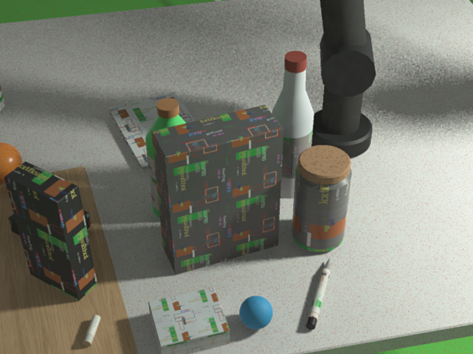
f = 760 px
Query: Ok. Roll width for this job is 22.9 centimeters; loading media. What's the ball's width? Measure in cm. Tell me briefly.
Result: The ball: about 4.1 centimeters.
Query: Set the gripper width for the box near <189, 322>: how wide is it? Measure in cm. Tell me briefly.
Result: 8.8 centimeters or so.
